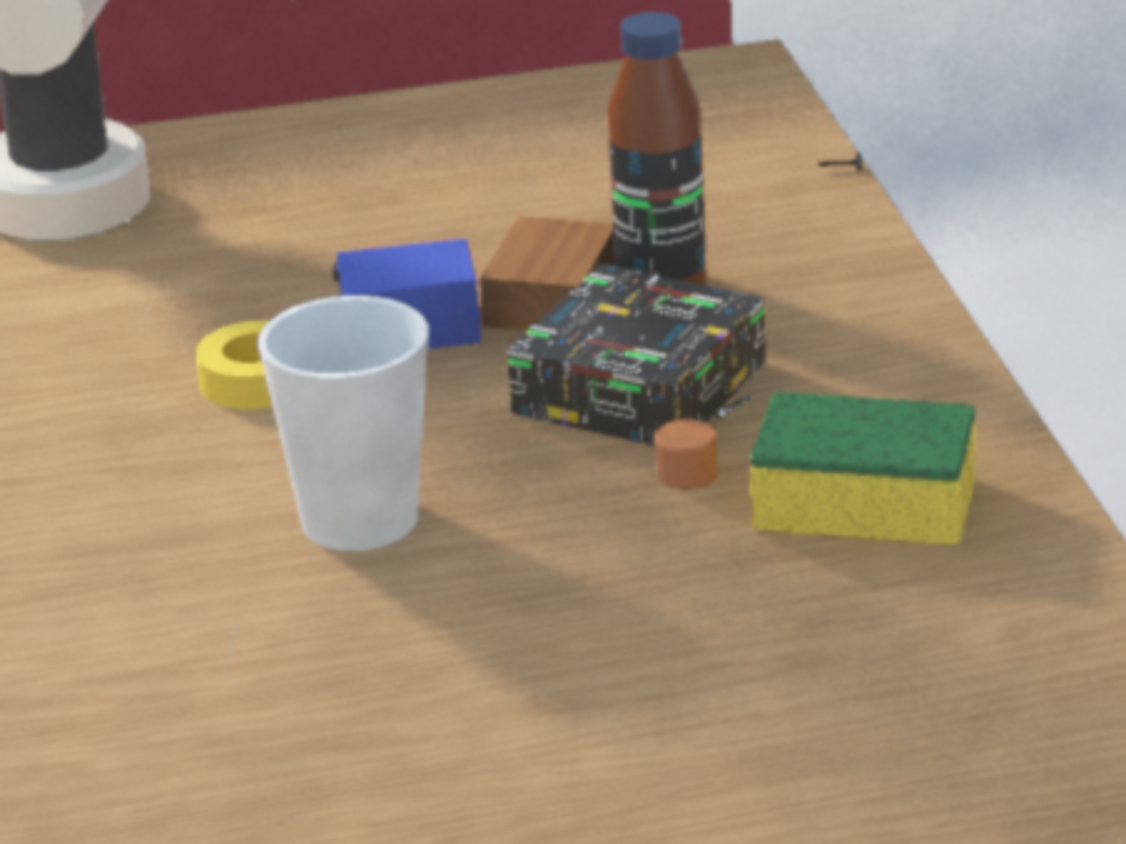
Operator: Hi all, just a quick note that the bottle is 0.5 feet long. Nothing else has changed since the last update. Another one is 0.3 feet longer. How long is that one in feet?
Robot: 0.8 feet
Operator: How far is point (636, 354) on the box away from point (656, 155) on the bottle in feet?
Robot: About 0.5 feet
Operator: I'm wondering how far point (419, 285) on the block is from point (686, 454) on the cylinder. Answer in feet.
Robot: About 0.7 feet
